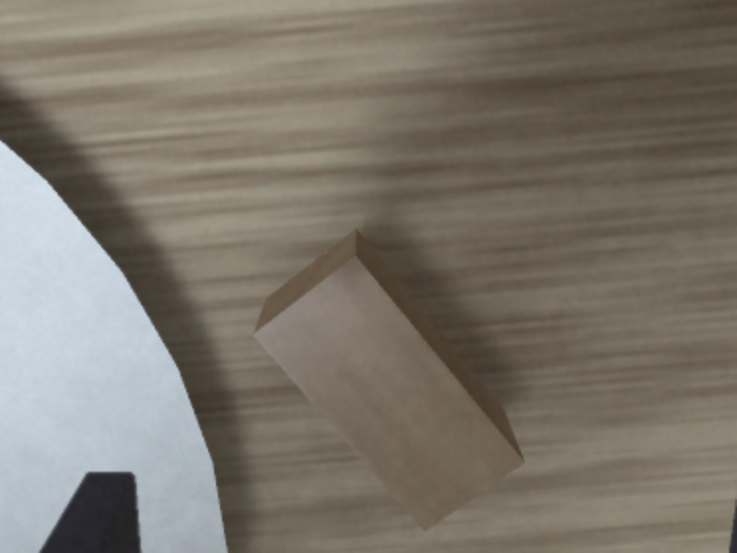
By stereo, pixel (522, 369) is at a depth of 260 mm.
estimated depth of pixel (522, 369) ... 260 mm
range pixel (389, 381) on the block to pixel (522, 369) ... 56 mm
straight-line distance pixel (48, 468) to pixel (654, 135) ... 209 mm
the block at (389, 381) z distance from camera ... 224 mm
